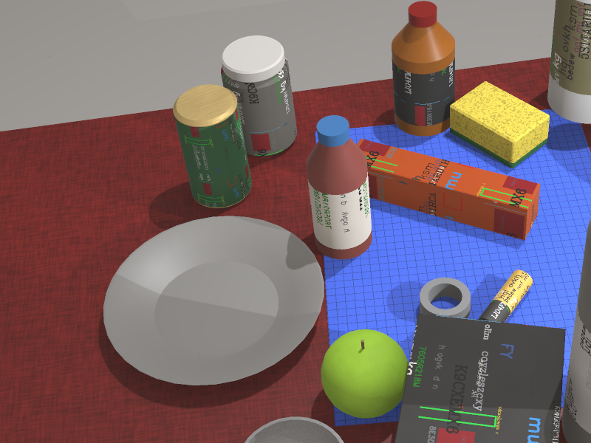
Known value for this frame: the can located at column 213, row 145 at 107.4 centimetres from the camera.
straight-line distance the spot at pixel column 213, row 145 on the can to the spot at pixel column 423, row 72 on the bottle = 23.9 centimetres
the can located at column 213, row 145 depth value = 107.4 centimetres
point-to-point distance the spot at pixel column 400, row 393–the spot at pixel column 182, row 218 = 34.7 centimetres
